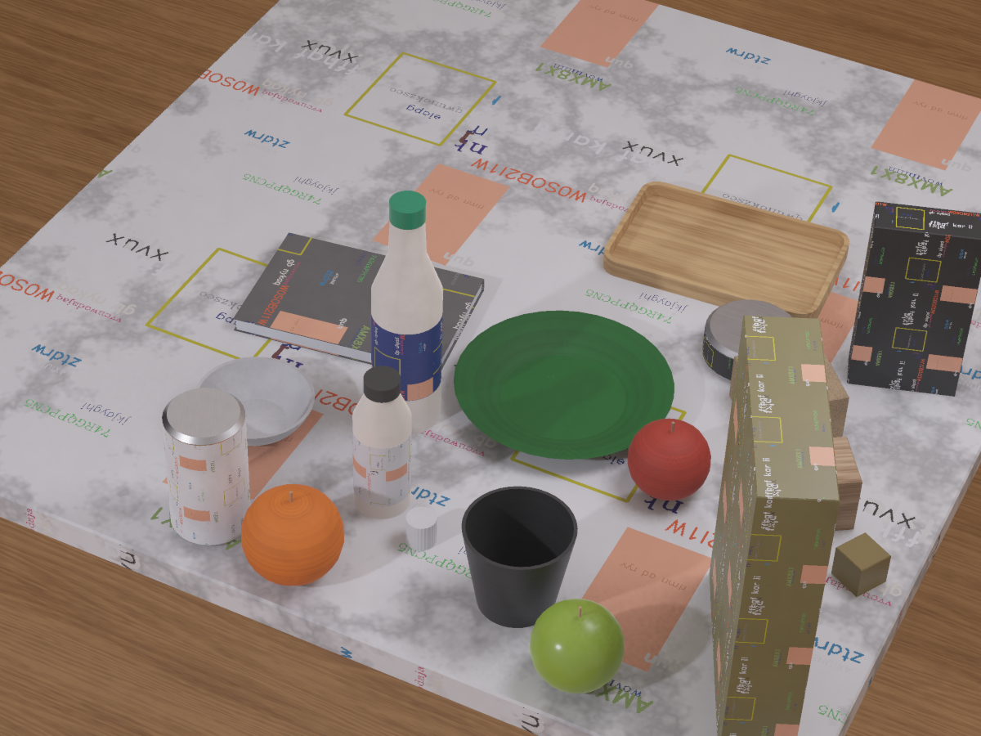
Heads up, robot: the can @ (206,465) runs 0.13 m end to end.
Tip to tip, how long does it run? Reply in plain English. It's 0.13 m long.
